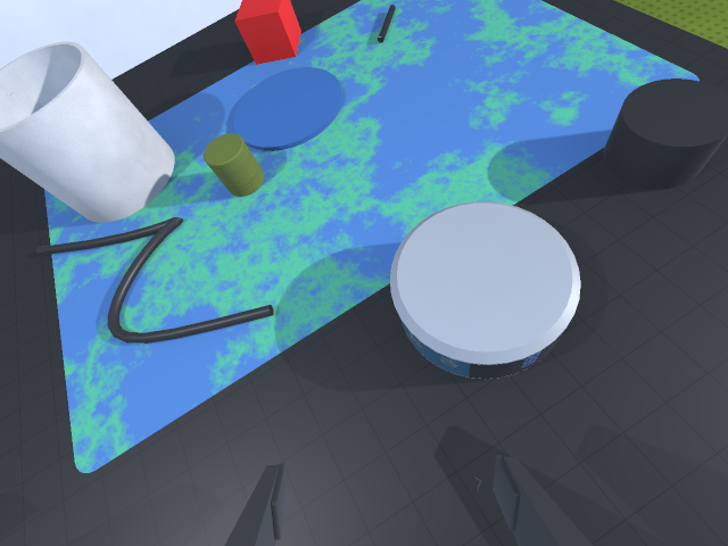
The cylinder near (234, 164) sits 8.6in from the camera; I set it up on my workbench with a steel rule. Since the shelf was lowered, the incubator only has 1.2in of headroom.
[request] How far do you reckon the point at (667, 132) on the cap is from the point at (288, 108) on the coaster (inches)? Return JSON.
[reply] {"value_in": 8.5}
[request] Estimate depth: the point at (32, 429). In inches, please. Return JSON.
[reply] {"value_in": 7.7}
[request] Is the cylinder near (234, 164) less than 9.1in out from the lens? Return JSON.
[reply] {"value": true}
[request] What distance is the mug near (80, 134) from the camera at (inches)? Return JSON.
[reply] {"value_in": 8.2}
